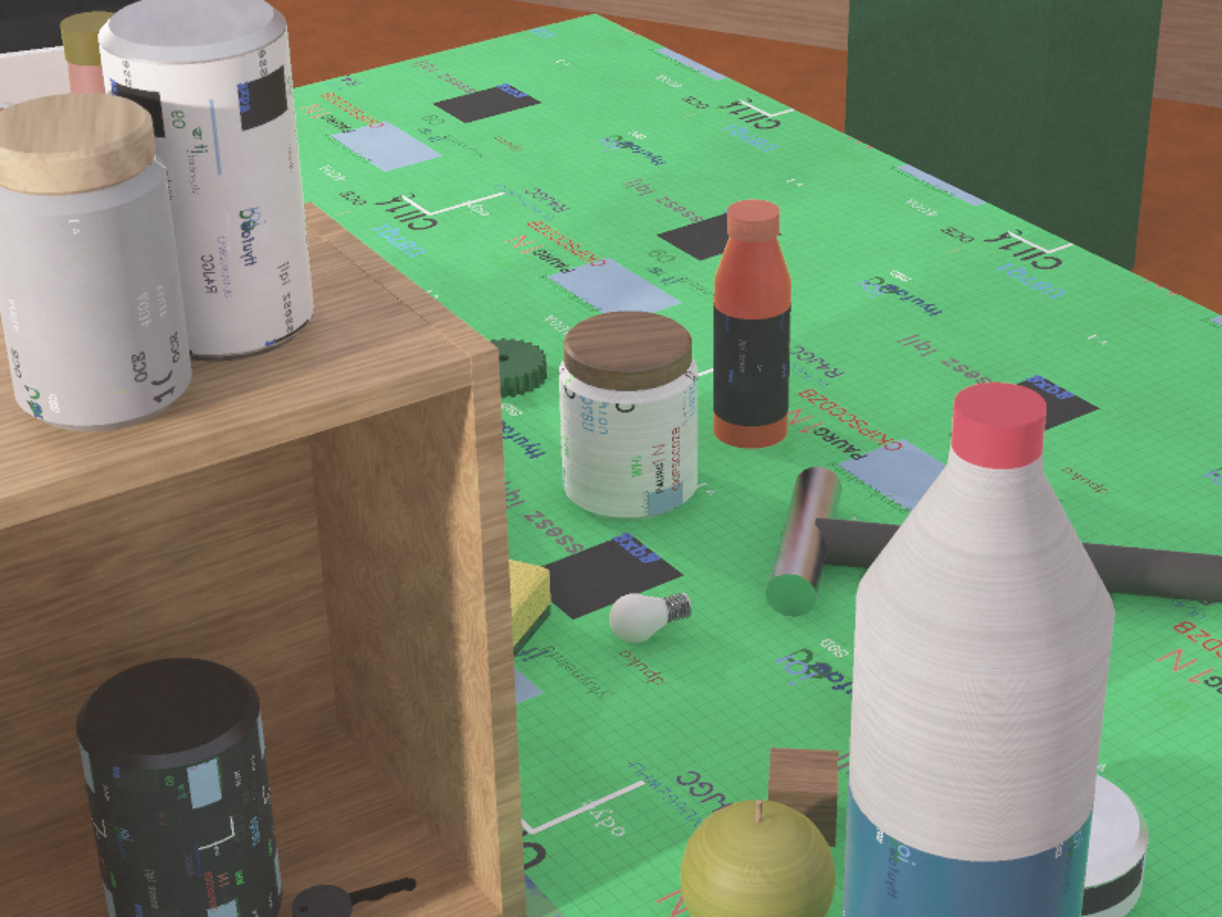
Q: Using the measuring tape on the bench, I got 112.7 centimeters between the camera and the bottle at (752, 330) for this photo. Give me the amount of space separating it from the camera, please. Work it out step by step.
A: Depth = 112.7 cm (your figure)
No estimate is needed, so the answer is 112.7 cm.
